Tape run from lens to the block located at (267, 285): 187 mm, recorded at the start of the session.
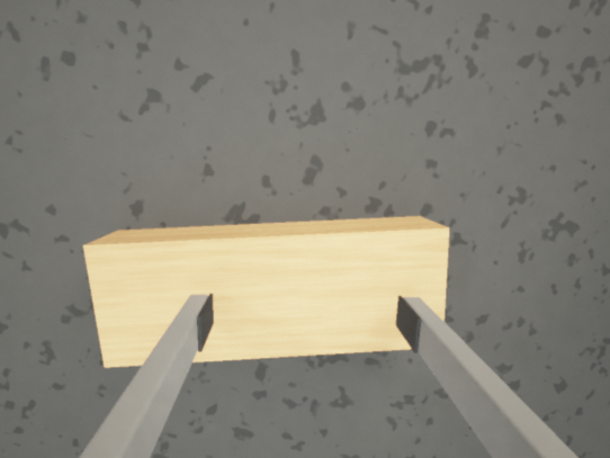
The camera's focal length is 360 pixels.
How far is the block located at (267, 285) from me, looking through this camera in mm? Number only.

187

